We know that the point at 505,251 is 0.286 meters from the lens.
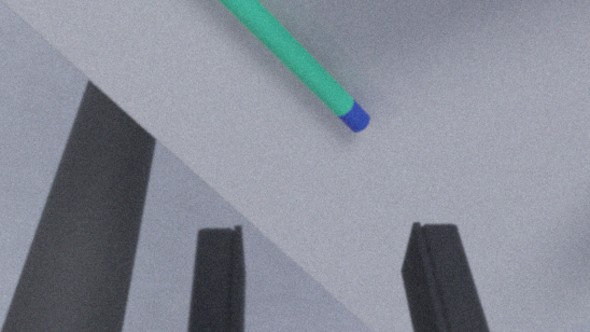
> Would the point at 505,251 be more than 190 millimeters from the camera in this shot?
Yes.
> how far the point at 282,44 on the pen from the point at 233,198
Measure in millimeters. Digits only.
87
